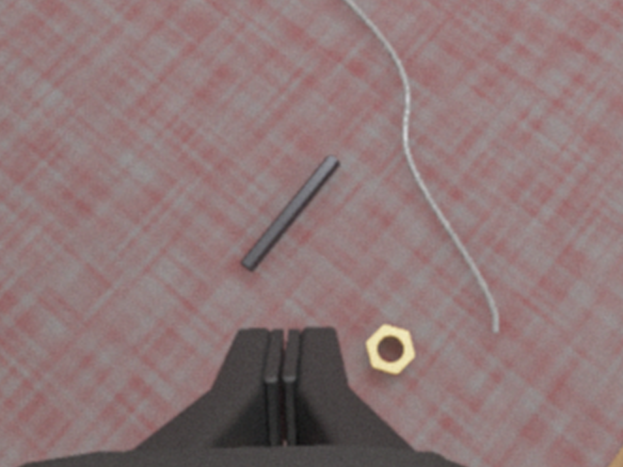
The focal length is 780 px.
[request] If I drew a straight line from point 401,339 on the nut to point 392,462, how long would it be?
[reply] 0.291 metres
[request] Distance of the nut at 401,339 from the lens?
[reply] 0.35 metres
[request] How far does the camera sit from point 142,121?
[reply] 0.397 metres
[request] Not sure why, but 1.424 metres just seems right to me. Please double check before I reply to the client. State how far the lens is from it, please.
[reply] 0.397 metres
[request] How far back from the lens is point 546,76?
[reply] 0.39 metres
